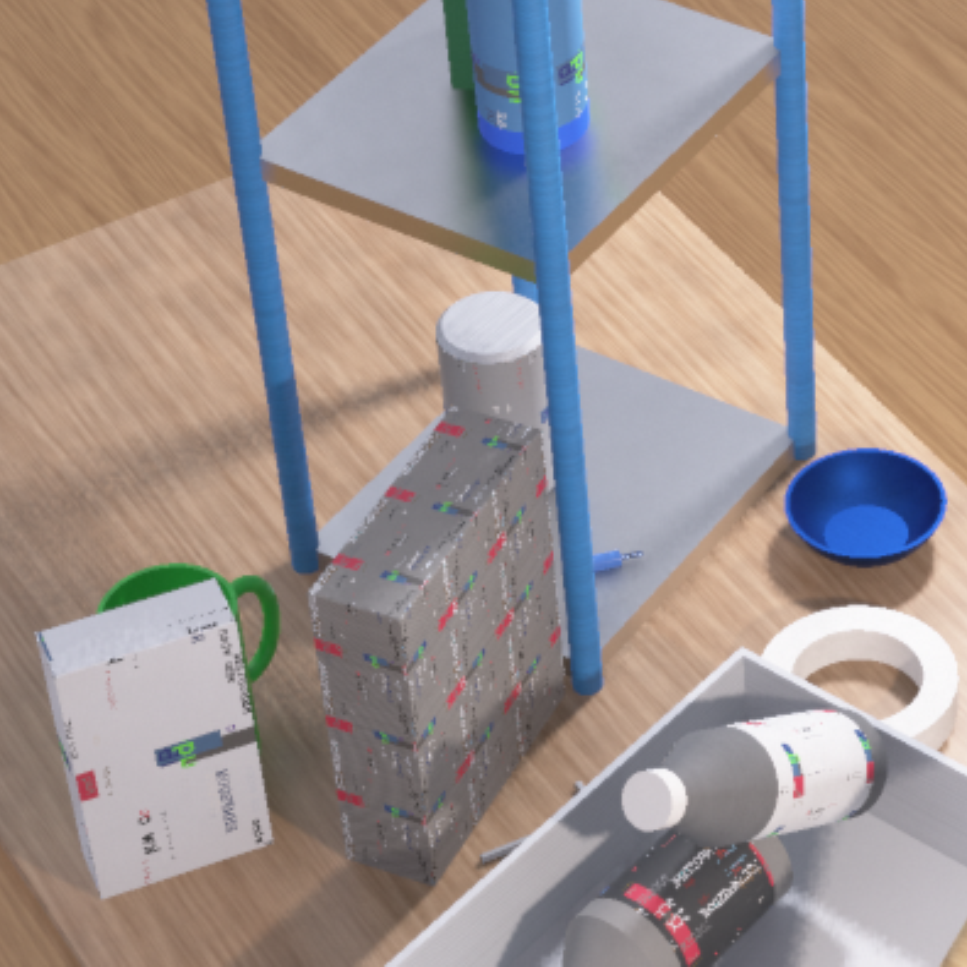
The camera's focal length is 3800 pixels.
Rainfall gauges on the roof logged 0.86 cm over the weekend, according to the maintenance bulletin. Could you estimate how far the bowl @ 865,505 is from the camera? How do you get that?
Actual size ≈ 8.2 cm
Endpoints: (821, 458), (914, 552)
Size in the image = √((914 − 821)² + (552 − 458)²) = 132 px
Distance from the camera = focal length × actual size / size in the image = 3800 × 8.2 / 132 = 236.1 cm
